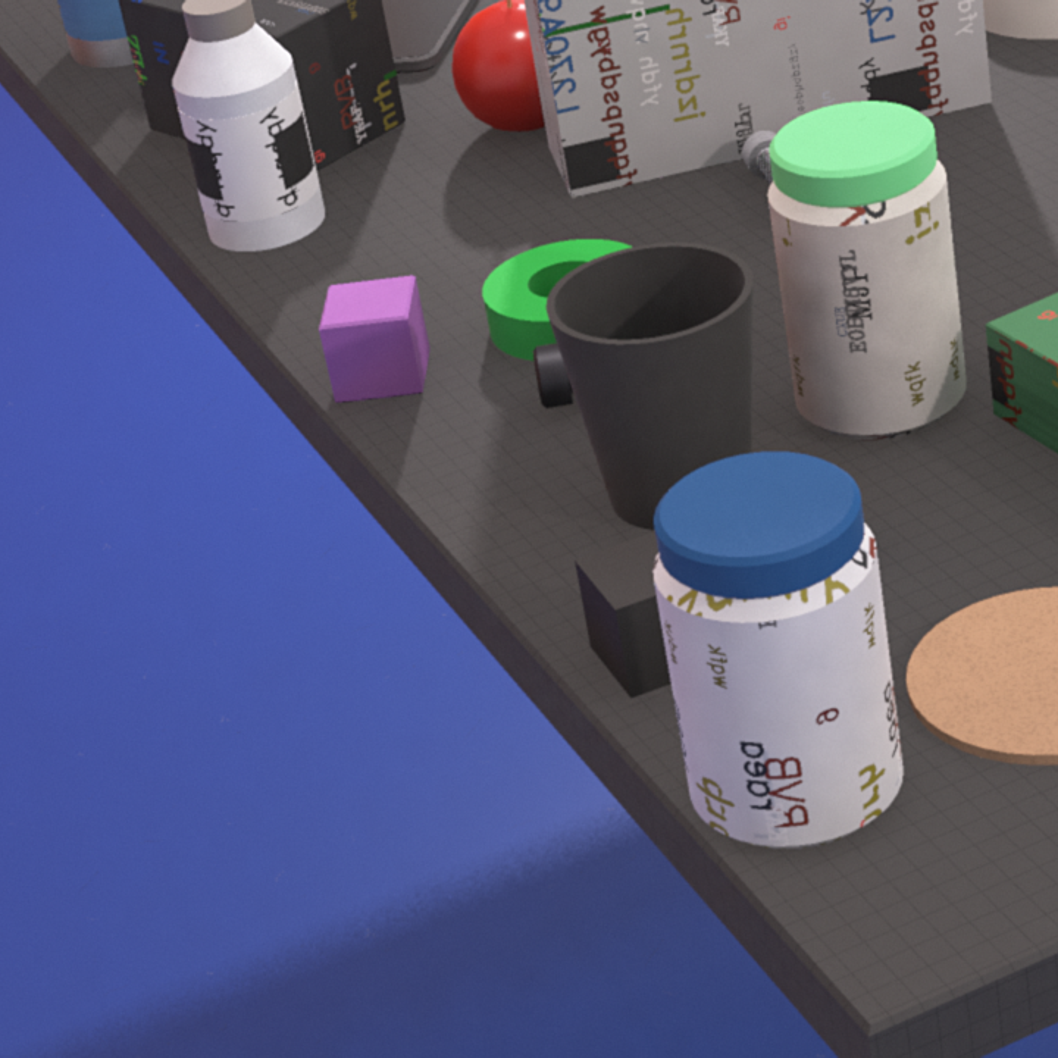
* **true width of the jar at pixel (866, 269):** 6.4 cm.
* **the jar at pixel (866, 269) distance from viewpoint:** 109.2 cm.
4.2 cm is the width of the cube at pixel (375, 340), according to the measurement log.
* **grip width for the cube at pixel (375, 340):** 4.2 cm.
